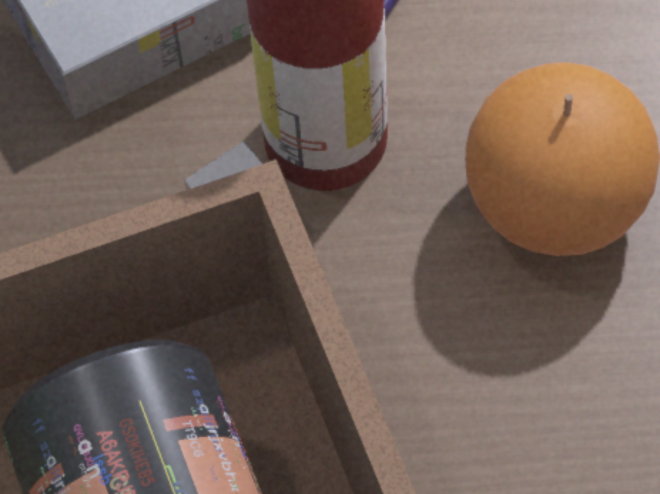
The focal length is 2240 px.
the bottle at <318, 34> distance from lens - 27.1 inches
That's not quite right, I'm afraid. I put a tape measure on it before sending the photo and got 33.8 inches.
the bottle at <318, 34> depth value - 33.8 inches
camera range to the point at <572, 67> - 35.9 inches
